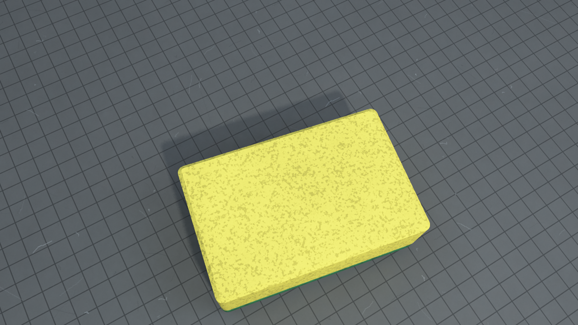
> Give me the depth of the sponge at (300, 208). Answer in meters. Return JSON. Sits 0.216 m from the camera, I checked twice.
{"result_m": 0.216}
